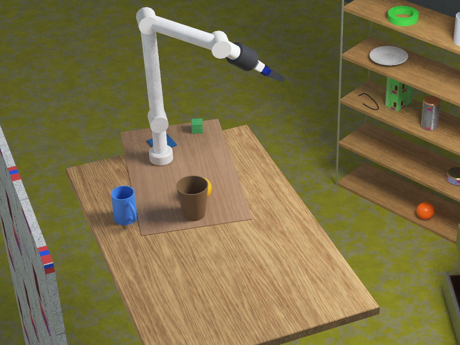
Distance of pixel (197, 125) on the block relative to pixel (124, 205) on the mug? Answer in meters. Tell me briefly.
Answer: 0.48 metres
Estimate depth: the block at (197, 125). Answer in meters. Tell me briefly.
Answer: 3.32 metres or so.
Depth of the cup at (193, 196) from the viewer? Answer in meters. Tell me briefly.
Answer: Its depth is about 2.92 metres.
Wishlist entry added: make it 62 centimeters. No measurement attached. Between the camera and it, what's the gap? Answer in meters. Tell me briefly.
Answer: The cup at (193, 196) sits about 2.92 metres away.
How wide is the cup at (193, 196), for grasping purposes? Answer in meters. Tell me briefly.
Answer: roughly 0.08 metres
